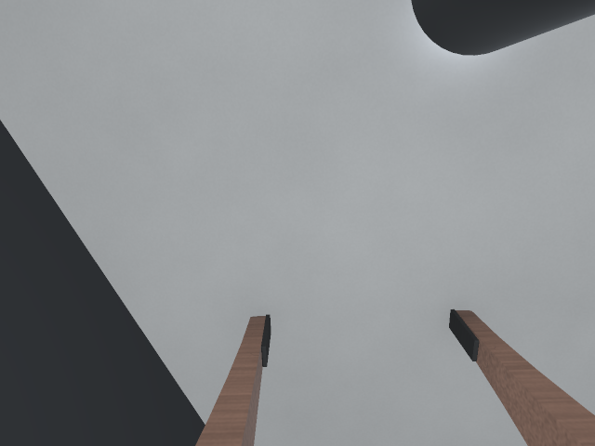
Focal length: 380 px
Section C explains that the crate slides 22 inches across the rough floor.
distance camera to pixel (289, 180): 4.8 inches
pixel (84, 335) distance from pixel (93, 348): 0.9 inches
